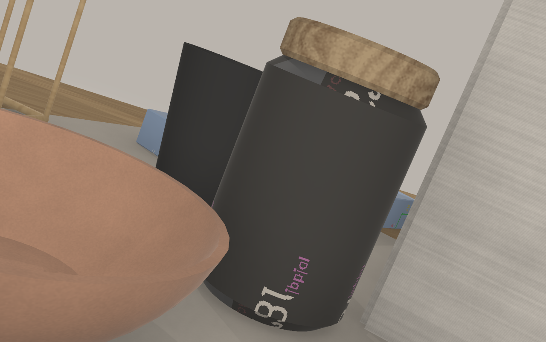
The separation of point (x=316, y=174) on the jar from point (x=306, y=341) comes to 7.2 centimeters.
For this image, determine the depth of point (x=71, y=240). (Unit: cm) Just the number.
22.7
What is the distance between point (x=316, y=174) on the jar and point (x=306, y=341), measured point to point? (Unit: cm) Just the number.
7.2
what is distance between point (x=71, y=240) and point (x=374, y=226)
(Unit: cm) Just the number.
12.1
